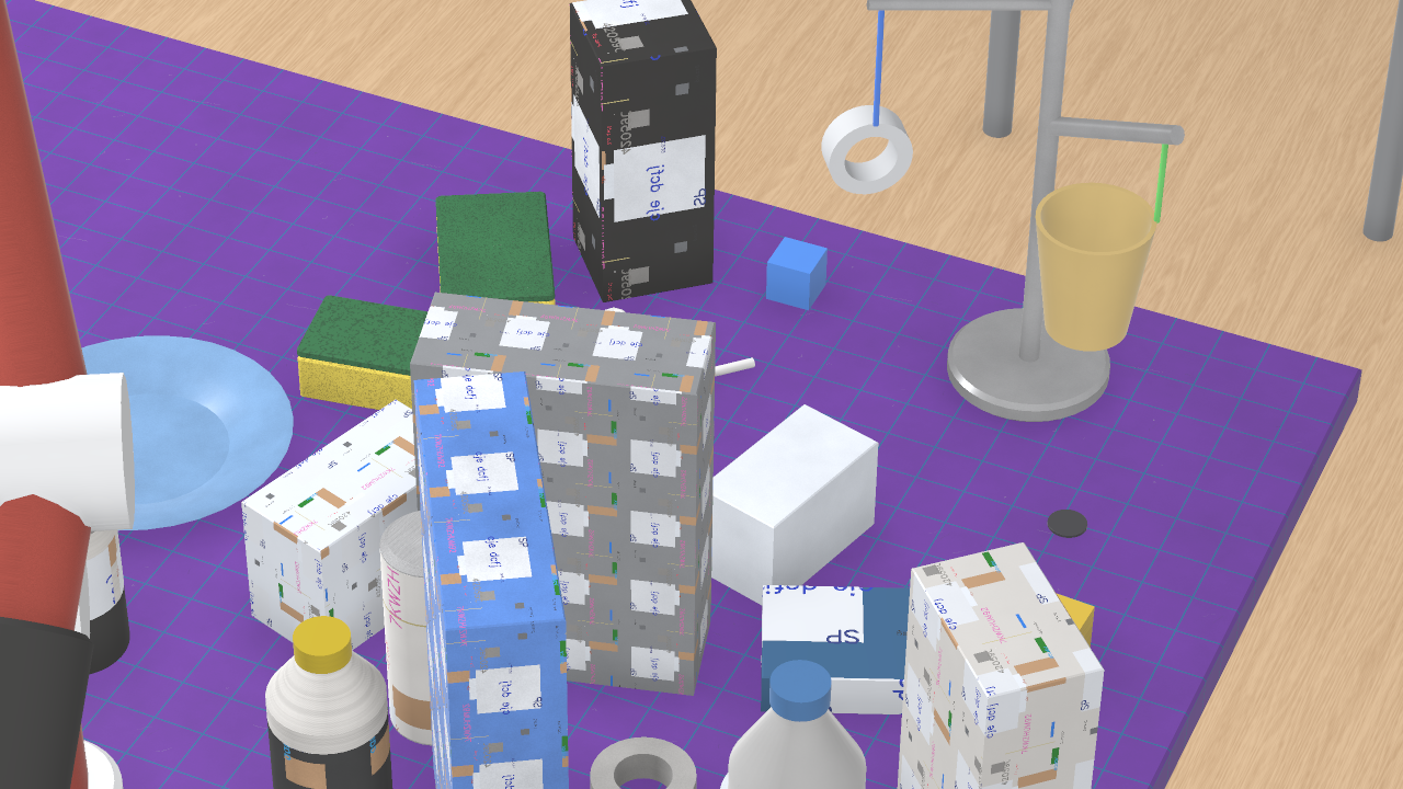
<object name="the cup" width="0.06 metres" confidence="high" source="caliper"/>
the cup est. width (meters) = 0.06
